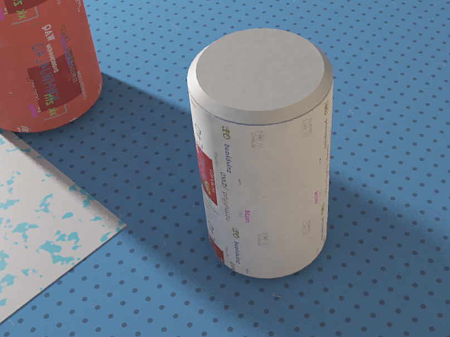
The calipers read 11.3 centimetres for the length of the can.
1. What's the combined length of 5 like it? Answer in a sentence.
That would be 56.5 centimetres.
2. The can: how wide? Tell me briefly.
5.4 centimetres wide.
